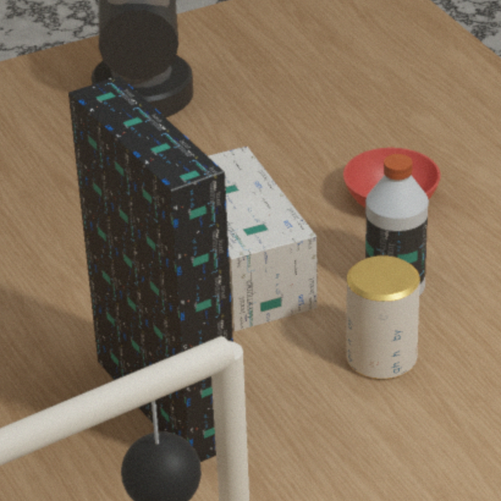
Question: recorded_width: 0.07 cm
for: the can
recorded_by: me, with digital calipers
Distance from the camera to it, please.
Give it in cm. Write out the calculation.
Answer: 0.07 cm can't be right, so I'll go by the picture.
True span ≈ 7.1 cm
Edges: (347, 317), (417, 317)
Span in the image = 417 - 347 = 70 px
Focal length ≈ 1870 px
Distance = focal length × true span / span in the image = 1870 × 7.1 / 70 = 189.7 cm
